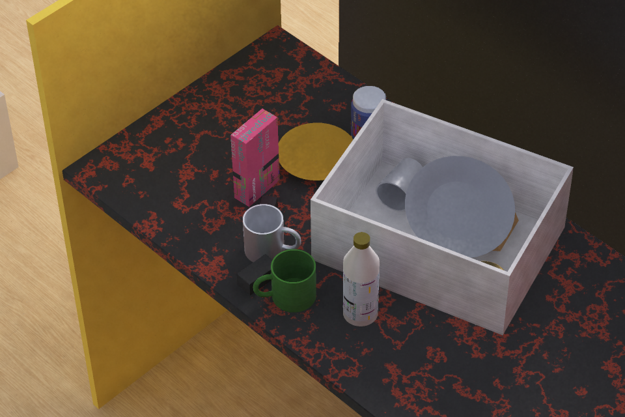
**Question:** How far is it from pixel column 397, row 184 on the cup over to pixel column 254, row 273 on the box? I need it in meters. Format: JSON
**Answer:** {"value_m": 0.34}

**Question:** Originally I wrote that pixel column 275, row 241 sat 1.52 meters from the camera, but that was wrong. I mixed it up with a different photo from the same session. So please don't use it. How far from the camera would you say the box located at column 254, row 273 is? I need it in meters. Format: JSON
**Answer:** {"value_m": 3.26}

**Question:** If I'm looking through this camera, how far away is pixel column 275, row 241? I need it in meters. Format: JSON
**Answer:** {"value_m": 3.28}

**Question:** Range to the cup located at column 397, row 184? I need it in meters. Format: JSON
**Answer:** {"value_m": 3.36}

